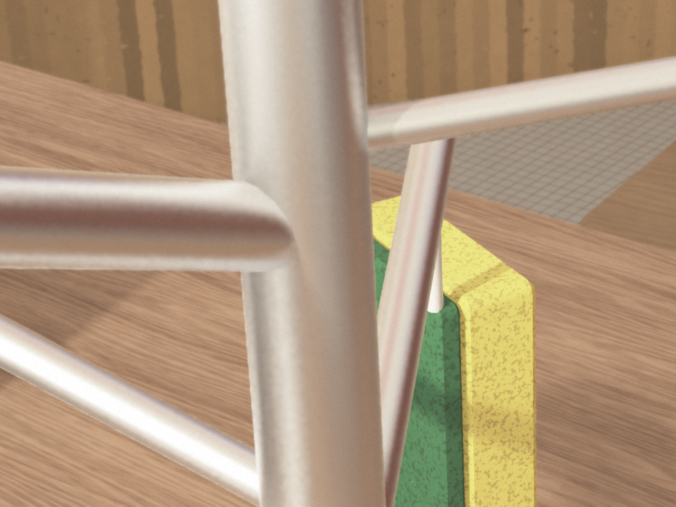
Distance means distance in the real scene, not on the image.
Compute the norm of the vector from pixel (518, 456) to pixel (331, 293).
18.2 centimetres
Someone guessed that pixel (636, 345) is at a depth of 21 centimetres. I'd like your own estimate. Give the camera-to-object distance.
77 centimetres
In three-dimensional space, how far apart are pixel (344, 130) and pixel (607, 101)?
3.8 centimetres
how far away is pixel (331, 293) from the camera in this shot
25.8 centimetres
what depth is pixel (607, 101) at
25.8 centimetres
